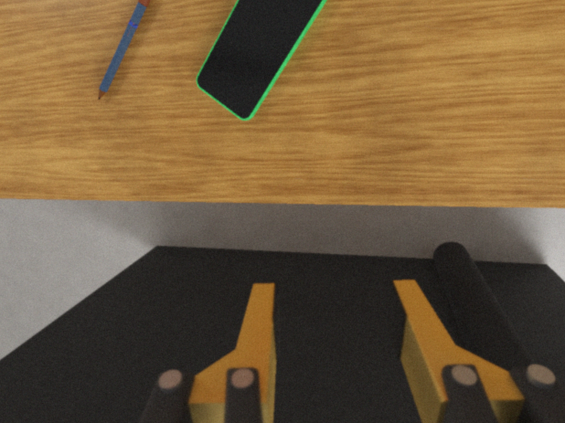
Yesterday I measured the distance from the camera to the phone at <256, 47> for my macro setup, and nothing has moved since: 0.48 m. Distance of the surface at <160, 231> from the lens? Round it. The camera is 1.66 m from the surface at <160, 231>.
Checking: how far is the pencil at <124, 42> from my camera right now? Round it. The camera is 0.52 m from the pencil at <124, 42>.
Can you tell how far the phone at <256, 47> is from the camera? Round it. The camera is 0.48 m from the phone at <256, 47>.
